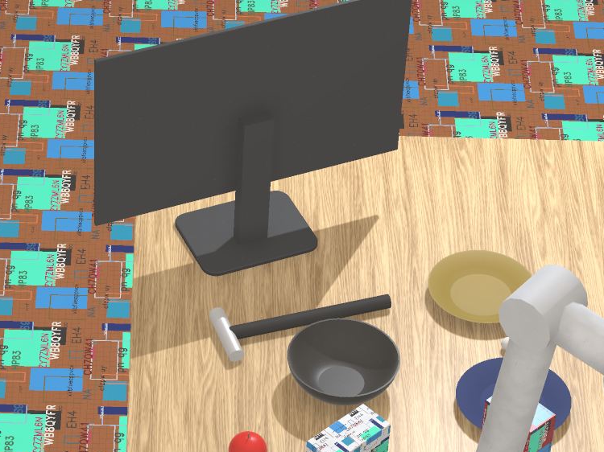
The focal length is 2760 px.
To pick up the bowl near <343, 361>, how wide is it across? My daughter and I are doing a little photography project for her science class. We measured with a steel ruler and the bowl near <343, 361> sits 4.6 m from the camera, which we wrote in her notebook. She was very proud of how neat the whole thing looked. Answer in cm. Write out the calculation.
Depth = 460.0 cm (from the question)
Opposite edges: (288, 361), (399, 361)
Size in pixels = 399 - 288 = 111 px
Real size = depth · size in pixels / focal length = 460.0 · 111 / 2760 = 18.5 cm
